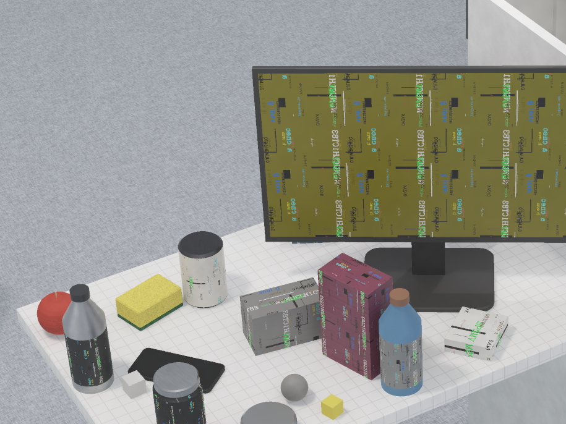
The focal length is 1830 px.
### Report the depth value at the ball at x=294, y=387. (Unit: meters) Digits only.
2.8

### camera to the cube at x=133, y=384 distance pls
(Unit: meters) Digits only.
2.84

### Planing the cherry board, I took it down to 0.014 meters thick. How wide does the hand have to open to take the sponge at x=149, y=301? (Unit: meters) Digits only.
0.07

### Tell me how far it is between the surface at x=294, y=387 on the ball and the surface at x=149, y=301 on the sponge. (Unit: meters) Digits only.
0.33

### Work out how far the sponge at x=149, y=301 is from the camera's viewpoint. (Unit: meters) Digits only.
2.99

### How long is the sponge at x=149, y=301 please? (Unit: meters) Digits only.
0.11

